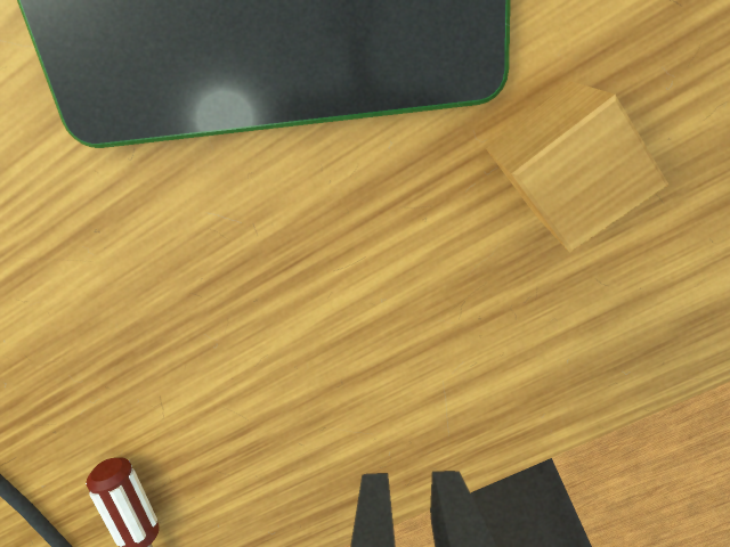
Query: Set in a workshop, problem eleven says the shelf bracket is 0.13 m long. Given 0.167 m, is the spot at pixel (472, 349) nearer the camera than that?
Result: No.
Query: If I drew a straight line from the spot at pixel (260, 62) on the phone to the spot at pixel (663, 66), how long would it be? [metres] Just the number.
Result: 0.14
